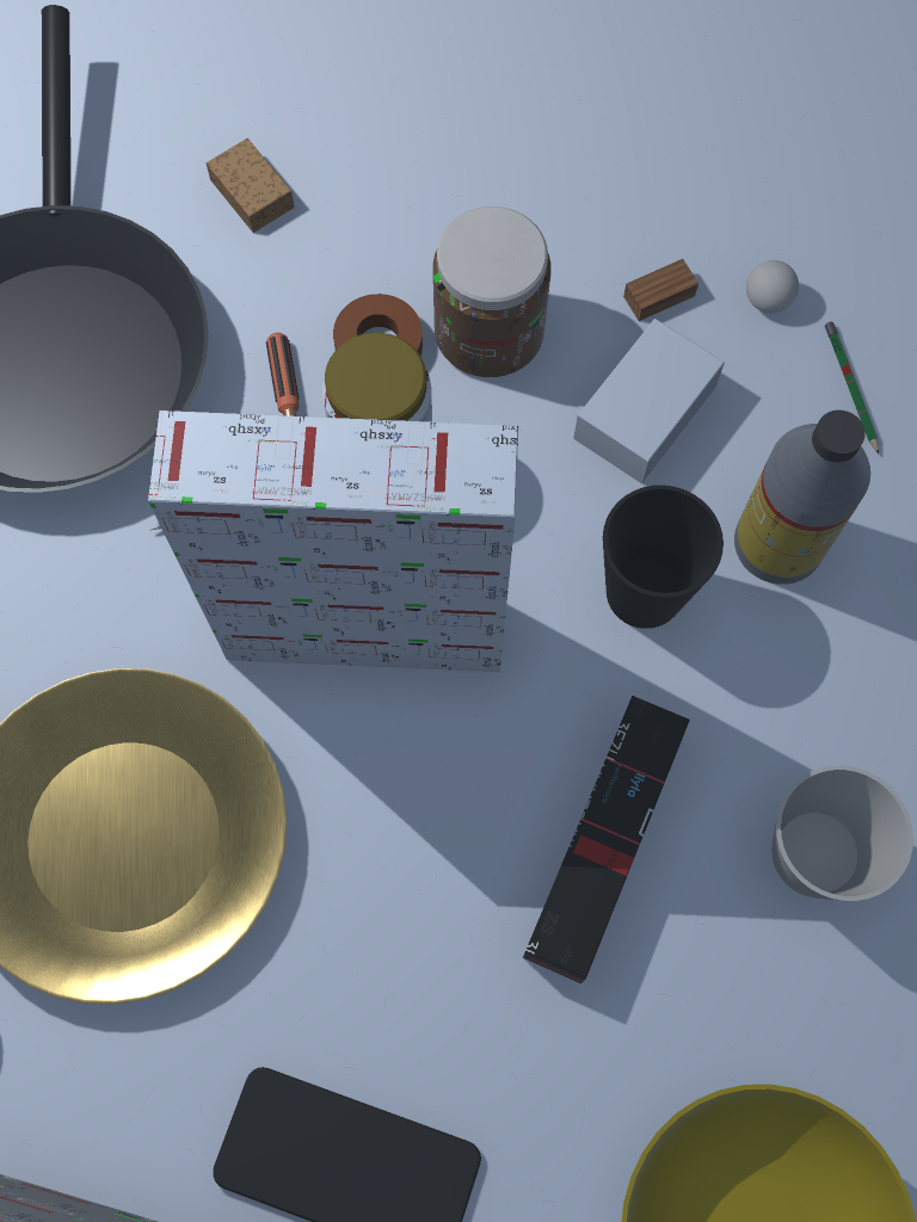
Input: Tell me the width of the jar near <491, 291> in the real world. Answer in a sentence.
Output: The physical width of the jar near <491, 291> comes out to 82 millimeters.
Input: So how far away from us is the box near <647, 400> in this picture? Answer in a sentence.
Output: The camera is separated from the box near <647, 400> by 1077 millimeters.
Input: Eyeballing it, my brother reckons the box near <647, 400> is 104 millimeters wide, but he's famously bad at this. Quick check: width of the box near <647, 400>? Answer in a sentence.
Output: Edge to edge, the box near <647, 400> spans 68 millimeters.
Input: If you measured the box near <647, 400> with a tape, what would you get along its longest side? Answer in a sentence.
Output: The span of the box near <647, 400> along its longest direction is 108 millimeters.
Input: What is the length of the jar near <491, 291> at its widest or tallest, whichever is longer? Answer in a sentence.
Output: The span of the jar near <491, 291> along its longest direction is 128 millimeters.
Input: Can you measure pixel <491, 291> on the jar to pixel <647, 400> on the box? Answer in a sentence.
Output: As the crow flies, pixel <491, 291> on the jar to pixel <647, 400> on the box is 144 millimeters.
